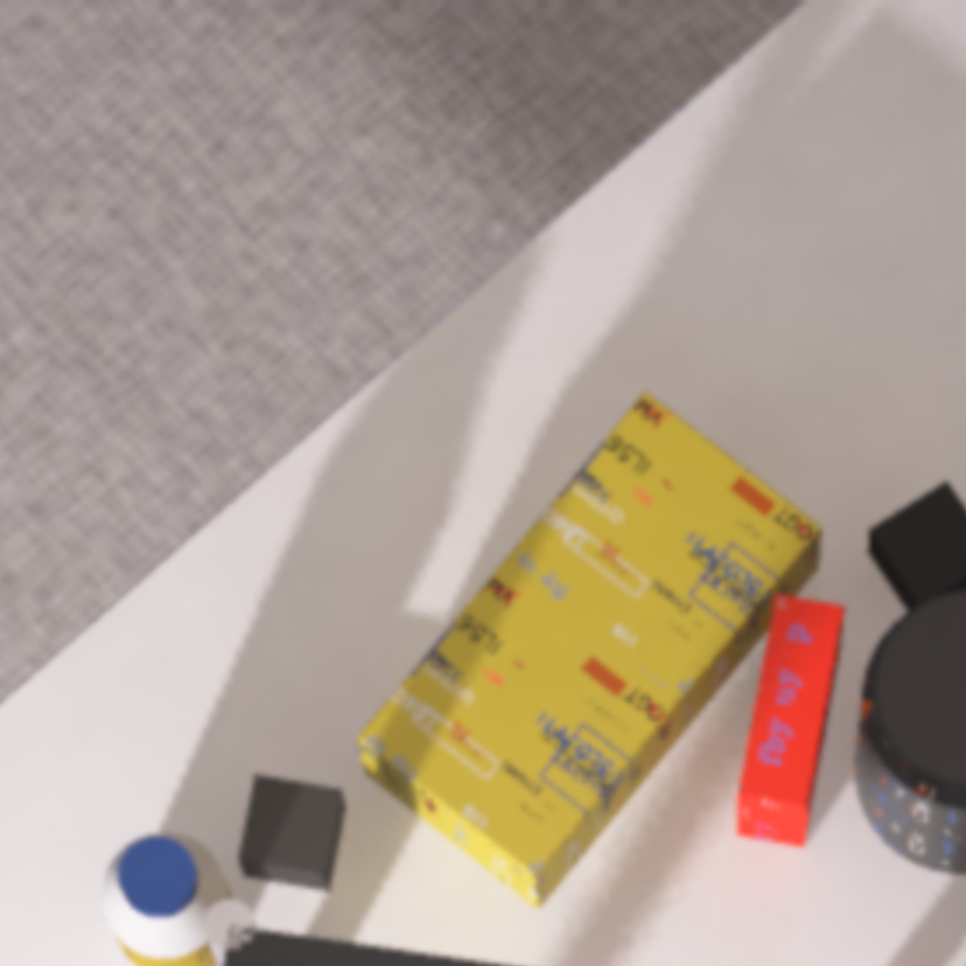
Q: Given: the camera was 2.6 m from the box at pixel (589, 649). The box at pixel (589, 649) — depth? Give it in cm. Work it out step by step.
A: Depth ≈ 260.0 cm (your figure)
There's nothing to calculate: the depth is 260.0 cm.
